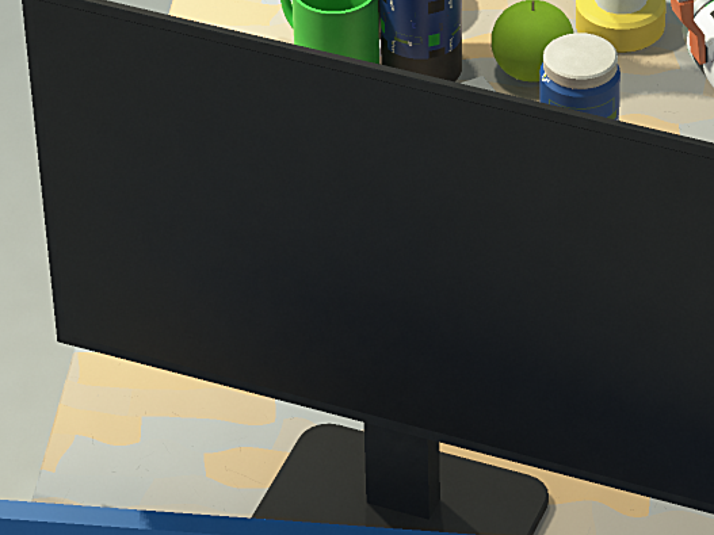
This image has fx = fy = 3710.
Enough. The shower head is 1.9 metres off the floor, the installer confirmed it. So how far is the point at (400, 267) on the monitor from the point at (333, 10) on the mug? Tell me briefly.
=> approx 0.69 metres
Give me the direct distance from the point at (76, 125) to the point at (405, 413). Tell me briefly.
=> Just about 0.35 metres.
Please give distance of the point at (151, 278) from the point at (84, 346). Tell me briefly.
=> I'd say 0.12 metres.
